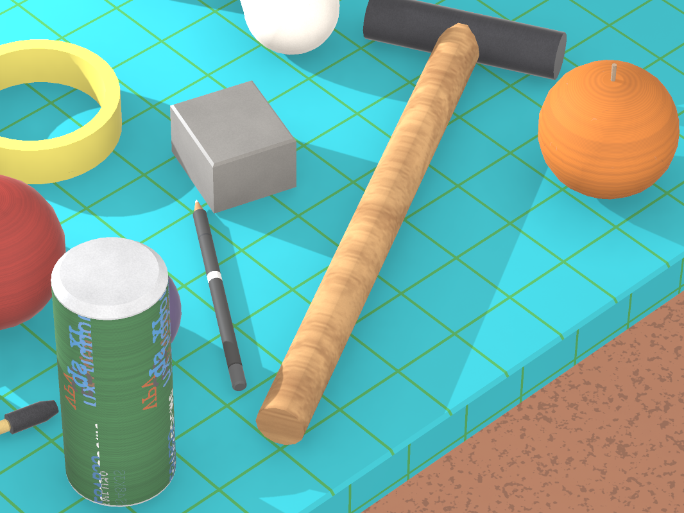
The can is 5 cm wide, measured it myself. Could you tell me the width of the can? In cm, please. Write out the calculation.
Physical span = 5.0 cm (given)
No estimate is needed, so the answer is 5.0 cm.
